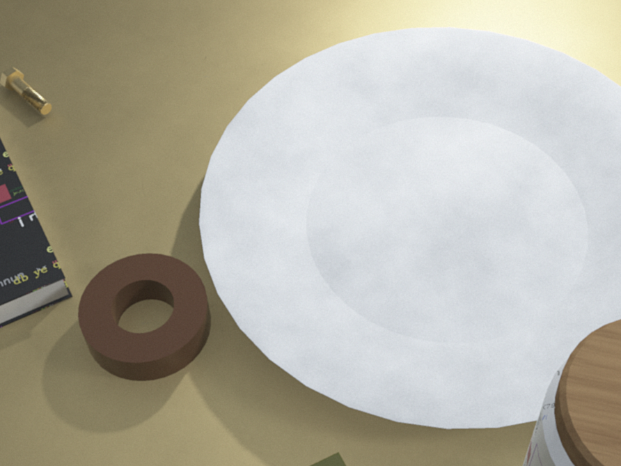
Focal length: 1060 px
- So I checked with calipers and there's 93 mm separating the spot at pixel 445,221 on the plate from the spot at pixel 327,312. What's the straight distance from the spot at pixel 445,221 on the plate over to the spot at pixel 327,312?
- 93 mm
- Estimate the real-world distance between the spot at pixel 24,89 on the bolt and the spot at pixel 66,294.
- 157 mm
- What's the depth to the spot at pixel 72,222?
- 628 mm
